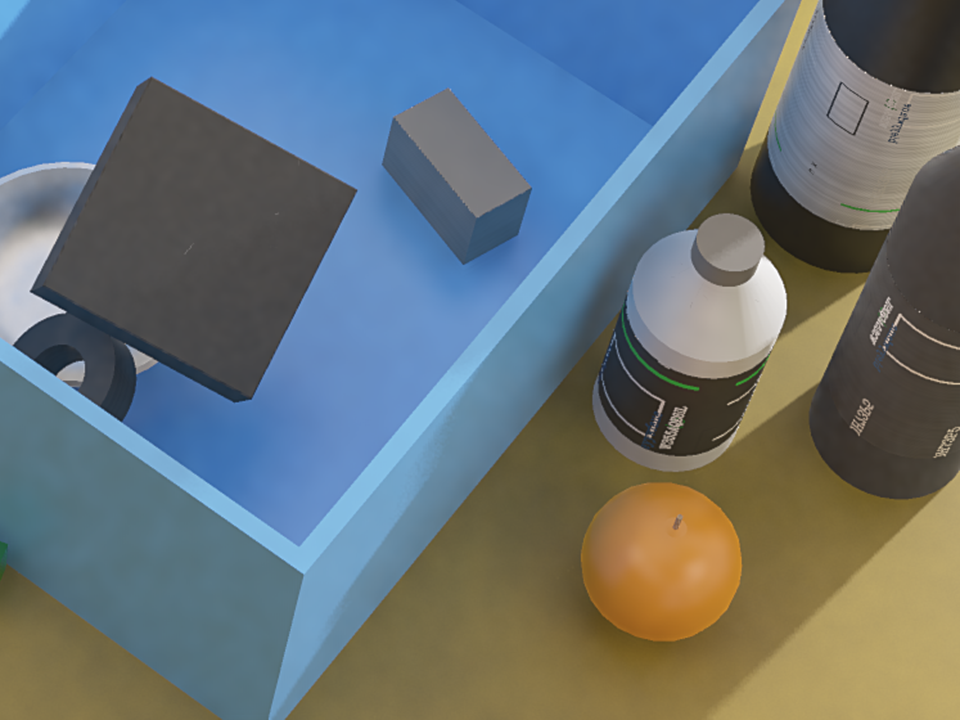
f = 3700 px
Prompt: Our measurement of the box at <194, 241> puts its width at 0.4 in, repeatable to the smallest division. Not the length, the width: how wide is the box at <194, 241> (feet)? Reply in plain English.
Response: It looks closer to 0.4 feet, so I'd double-check that 0.4 in.

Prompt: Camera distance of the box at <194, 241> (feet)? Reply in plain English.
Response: Its depth is about 5.4 feet.

